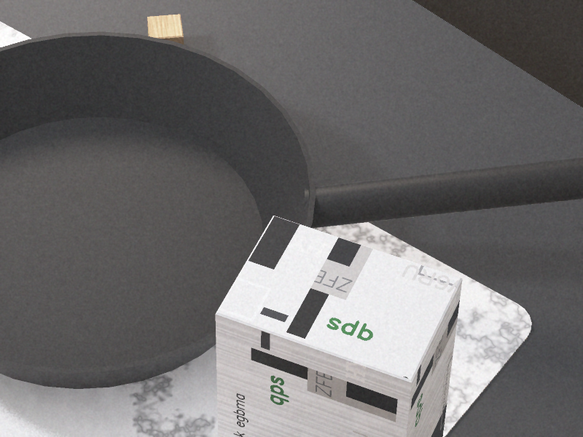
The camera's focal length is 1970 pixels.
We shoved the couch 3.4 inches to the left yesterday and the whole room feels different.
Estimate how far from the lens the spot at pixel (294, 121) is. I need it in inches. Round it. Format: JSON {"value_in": 44}
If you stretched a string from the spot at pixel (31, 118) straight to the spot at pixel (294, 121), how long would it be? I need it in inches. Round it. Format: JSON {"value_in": 6}
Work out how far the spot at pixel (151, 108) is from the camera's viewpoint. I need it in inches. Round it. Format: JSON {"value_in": 44}
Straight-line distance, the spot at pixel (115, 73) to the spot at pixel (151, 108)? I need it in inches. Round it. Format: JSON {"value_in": 1}
